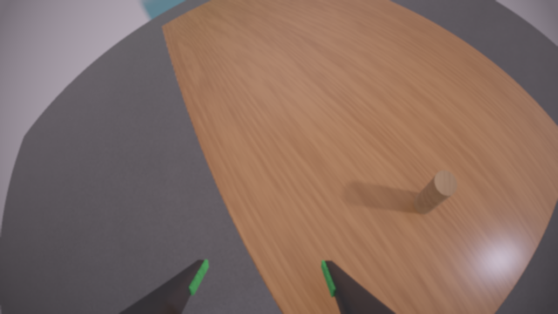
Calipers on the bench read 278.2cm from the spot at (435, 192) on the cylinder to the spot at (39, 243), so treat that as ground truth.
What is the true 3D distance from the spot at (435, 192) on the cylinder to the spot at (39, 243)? 278.2cm
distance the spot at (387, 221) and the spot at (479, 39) 248.8cm
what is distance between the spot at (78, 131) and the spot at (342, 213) 285.5cm
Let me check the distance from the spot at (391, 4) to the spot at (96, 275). 192.9cm
